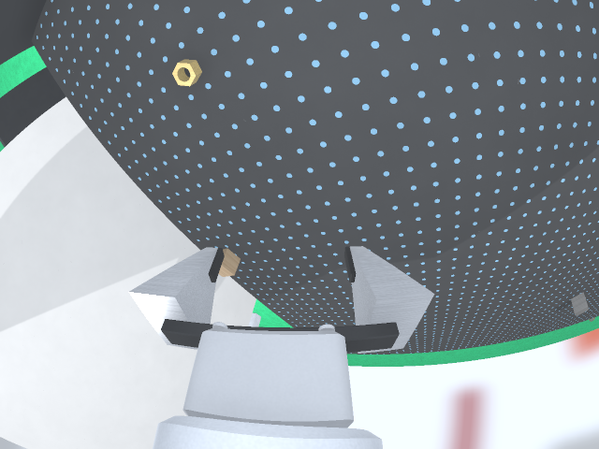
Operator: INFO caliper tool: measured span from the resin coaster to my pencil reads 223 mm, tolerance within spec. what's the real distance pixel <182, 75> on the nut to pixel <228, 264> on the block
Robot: about 210 mm
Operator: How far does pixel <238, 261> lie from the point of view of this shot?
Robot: about 296 mm
